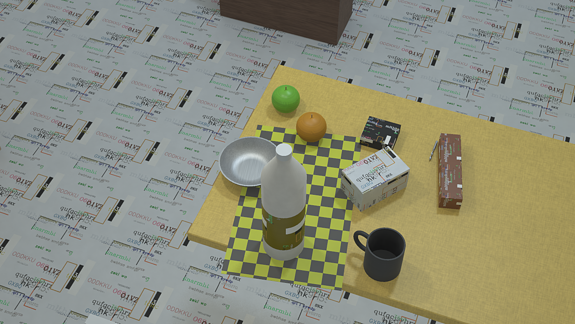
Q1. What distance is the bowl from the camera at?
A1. 1.86 m.

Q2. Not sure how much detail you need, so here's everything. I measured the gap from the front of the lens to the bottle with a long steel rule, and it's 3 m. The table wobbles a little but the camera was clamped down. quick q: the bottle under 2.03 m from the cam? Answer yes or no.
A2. No.

